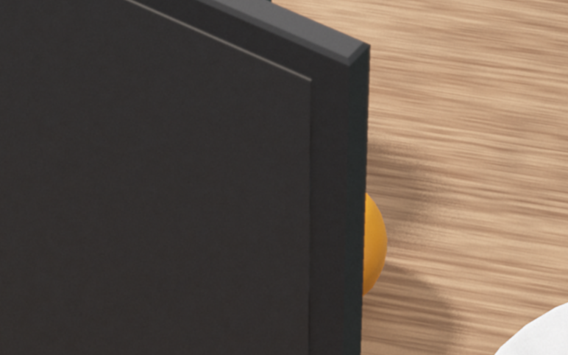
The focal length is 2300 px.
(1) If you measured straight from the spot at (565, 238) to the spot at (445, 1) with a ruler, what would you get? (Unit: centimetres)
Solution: 18.2 centimetres
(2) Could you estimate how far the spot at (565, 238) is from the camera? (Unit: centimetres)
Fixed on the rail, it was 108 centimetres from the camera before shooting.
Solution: 108 centimetres
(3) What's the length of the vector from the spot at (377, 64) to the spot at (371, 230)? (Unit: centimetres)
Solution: 17.5 centimetres
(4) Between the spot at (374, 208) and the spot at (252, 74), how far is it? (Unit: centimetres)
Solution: 54.9 centimetres
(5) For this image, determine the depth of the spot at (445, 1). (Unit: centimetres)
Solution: 120.7 centimetres
